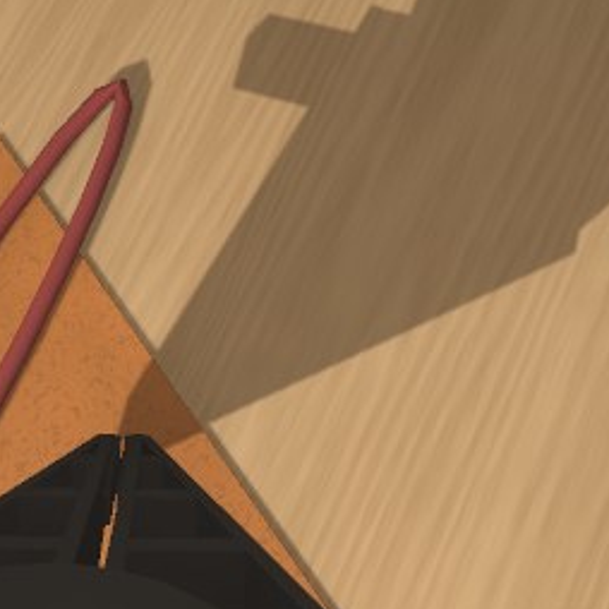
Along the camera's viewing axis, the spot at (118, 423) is 13.3 cm out.
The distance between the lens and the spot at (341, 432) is 13.7 cm.
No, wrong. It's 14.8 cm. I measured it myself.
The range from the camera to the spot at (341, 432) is 14.8 cm.
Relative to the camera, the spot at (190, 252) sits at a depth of 15.2 cm.
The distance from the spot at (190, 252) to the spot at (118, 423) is 4.8 cm.
